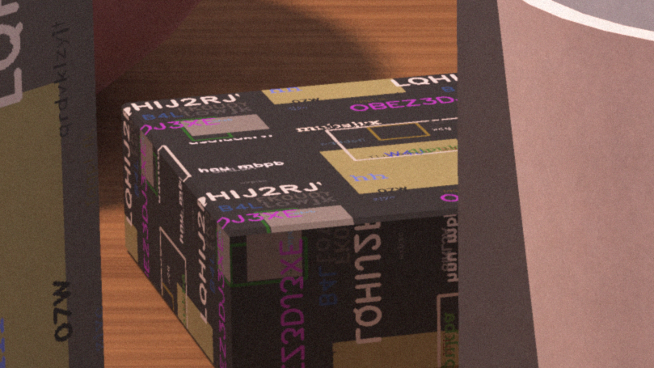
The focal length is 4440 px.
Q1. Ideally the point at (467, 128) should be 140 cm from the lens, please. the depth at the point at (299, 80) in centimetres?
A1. Roughly 88.6 centimeters

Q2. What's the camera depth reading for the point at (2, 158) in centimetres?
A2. Roughly 61.9 centimeters

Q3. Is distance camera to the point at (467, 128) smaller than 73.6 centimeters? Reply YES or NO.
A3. YES

